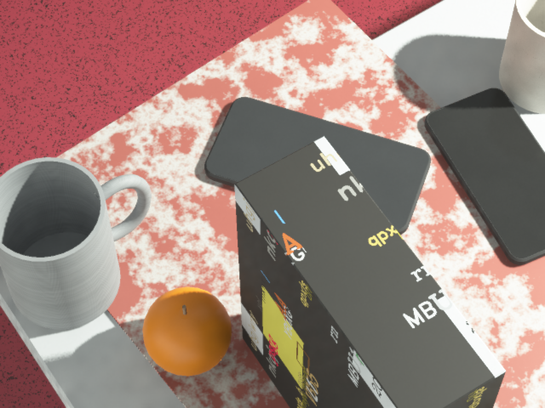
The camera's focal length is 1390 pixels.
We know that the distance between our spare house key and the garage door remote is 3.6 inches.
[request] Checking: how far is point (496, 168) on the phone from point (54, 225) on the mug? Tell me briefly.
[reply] ~13 inches
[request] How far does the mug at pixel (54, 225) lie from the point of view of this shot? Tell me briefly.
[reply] It's 39.8 inches away.
